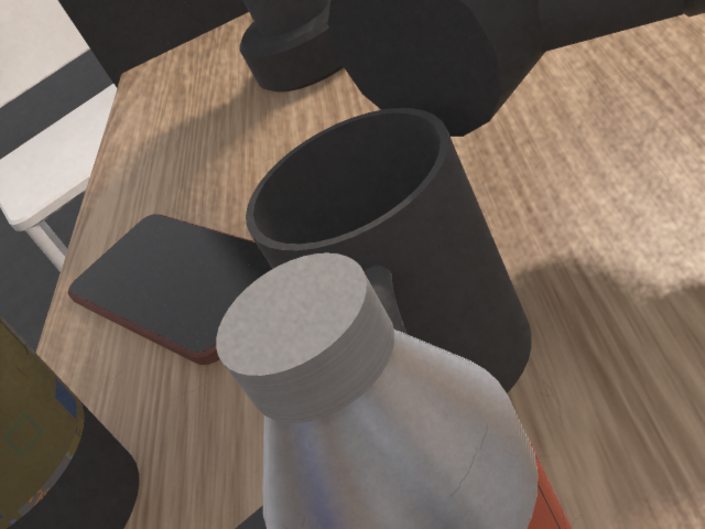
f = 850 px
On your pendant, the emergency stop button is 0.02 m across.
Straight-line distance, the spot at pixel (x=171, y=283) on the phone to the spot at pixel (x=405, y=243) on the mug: 0.22 m.
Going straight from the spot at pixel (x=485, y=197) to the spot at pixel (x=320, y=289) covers 0.26 m.
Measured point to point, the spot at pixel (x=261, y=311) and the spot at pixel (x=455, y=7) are 0.15 m apart.
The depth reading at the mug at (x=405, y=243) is 0.26 m.
